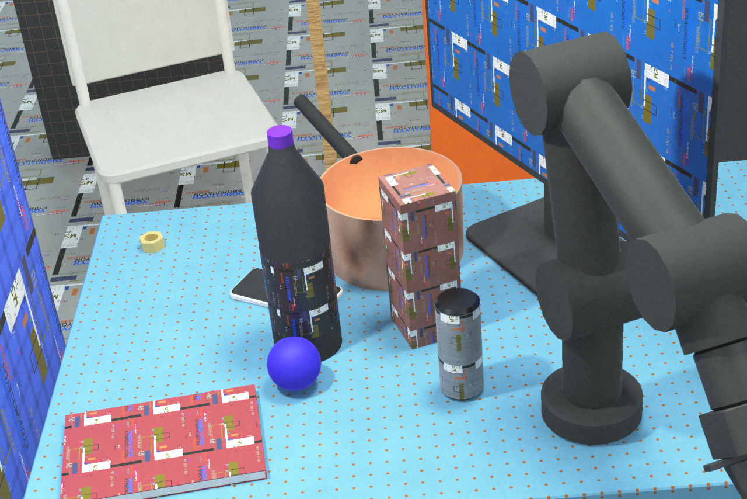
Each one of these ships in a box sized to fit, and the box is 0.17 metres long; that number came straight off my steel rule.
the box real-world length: 0.17 metres
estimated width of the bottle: 0.06 metres
